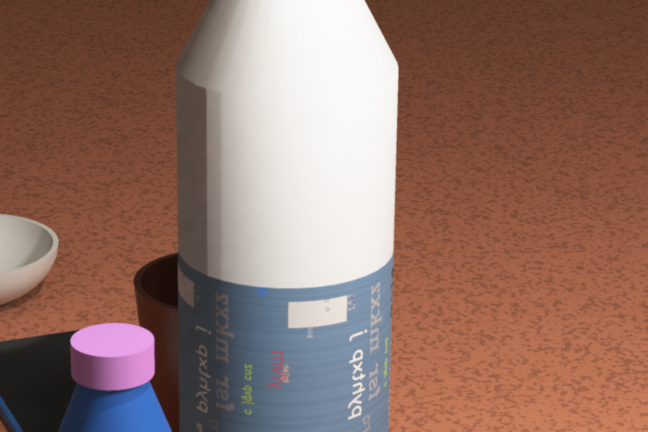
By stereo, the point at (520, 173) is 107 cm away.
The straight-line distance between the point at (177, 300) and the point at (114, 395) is 17 cm.
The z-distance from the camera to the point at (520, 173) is 107 cm.
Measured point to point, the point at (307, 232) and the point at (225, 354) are 5 cm apart.
